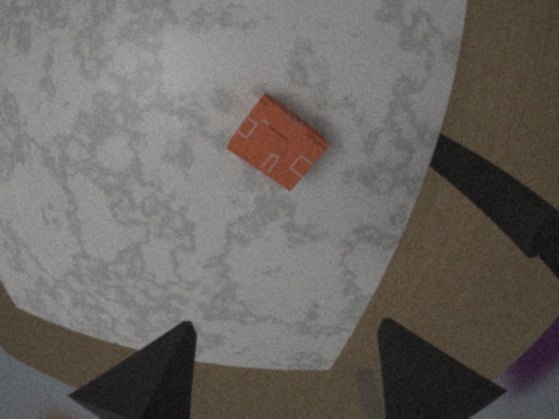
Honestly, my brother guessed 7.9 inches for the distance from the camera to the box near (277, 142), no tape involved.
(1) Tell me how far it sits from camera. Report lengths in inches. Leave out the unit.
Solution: 7.6
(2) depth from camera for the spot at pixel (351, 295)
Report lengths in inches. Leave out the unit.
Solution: 12.9
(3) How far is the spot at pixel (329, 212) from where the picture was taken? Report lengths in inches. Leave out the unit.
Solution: 10.4
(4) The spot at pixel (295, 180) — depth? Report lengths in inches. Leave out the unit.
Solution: 8.3
